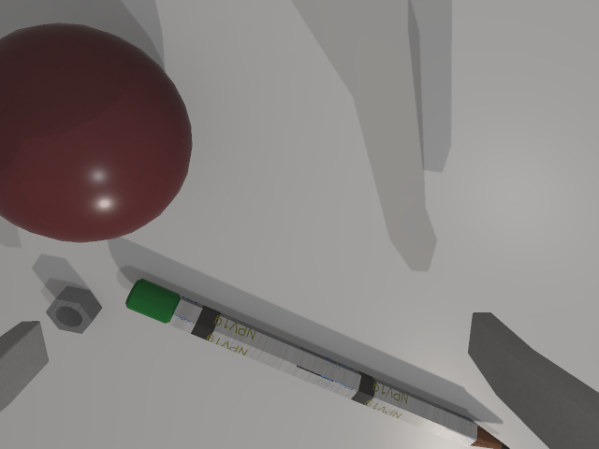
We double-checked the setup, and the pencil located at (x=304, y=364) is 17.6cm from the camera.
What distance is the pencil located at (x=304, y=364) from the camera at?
The depth is 17.6cm.
